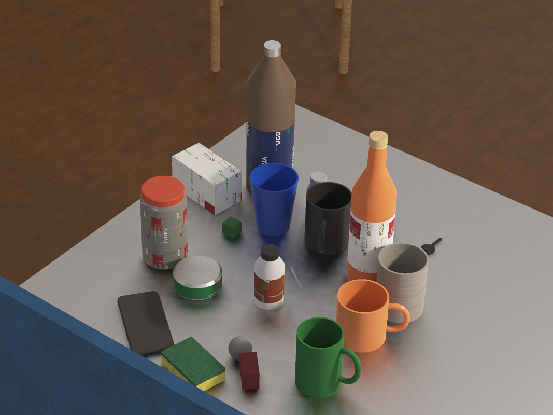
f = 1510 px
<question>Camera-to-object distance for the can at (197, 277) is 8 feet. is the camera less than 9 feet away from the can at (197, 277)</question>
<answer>yep</answer>
